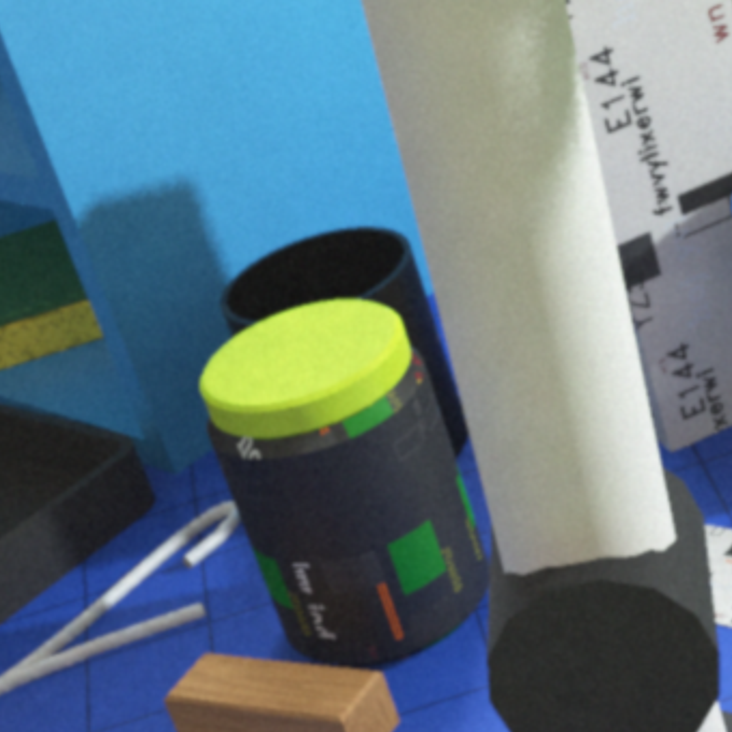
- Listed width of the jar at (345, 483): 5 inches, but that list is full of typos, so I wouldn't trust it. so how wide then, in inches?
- Approximately 3 inches
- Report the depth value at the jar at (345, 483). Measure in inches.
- Approximately 34 inches
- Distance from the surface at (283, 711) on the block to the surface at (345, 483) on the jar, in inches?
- Approximately 3 inches
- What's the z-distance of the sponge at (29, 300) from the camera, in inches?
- Approximately 47 inches
